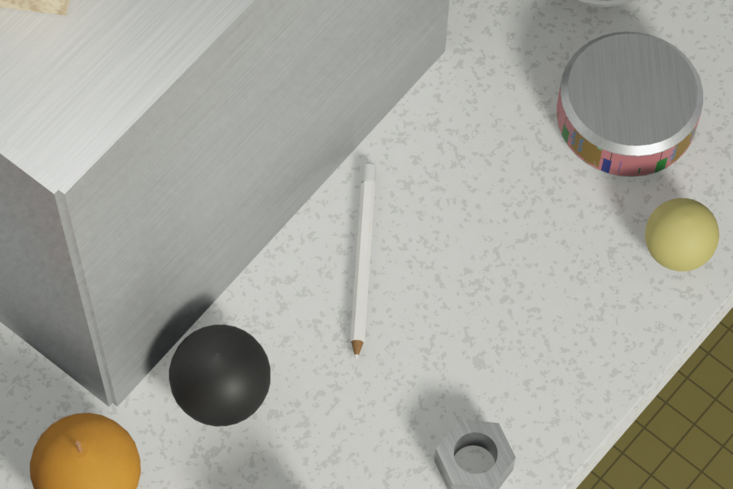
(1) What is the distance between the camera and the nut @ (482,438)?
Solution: 1205 mm
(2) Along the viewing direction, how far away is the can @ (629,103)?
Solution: 1275 mm
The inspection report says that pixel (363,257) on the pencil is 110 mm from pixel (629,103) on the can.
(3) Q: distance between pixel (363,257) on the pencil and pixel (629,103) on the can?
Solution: 110 mm
